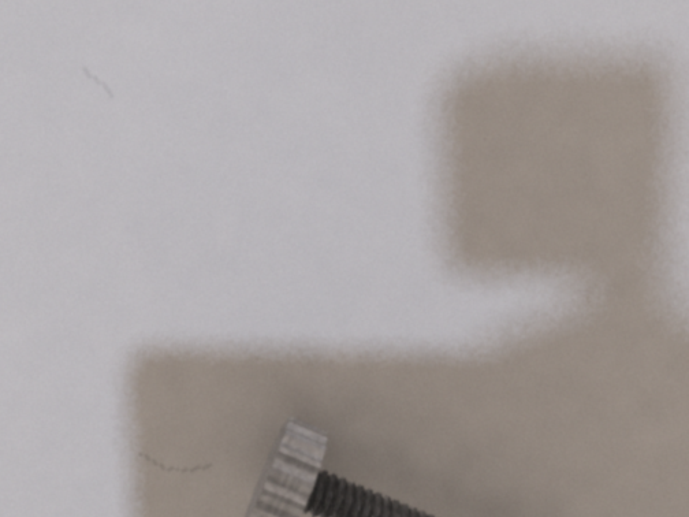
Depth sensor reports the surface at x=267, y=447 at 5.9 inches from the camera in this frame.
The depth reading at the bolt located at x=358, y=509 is 5.3 inches.
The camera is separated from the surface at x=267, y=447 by 5.9 inches.
